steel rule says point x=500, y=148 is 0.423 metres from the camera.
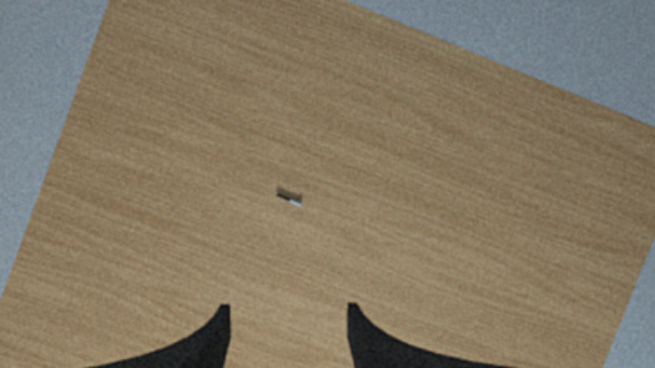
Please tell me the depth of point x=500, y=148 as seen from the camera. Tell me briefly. That's given as 0.423 metres.
